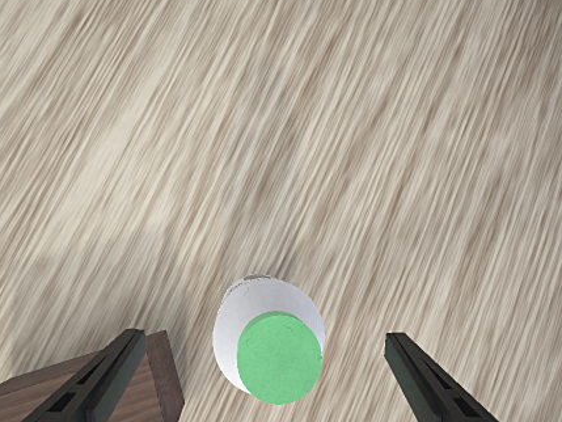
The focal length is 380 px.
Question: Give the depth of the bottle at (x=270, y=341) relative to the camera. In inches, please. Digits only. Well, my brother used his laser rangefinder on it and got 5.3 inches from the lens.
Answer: 5.3

